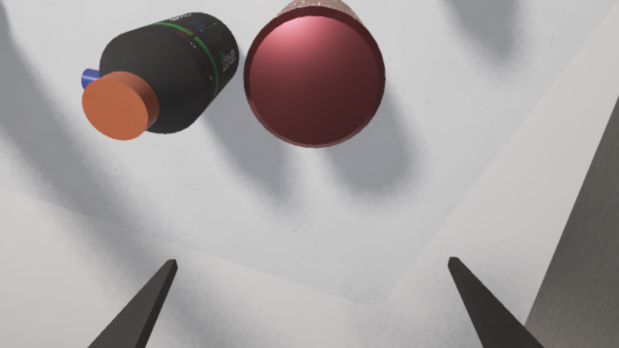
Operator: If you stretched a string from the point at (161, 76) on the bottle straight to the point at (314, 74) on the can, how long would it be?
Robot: My estimate is 7.7 centimeters.
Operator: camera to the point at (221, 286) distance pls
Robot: That's 41.4 centimeters.
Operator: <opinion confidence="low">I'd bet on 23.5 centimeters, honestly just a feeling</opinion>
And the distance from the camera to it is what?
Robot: Roughly 41.4 centimeters from the viewpoint.
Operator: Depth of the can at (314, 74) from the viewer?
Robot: Around 17.6 centimeters.
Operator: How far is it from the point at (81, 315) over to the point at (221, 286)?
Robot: About 19.7 centimeters apart.
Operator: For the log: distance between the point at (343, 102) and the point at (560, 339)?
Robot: 216.2 centimeters
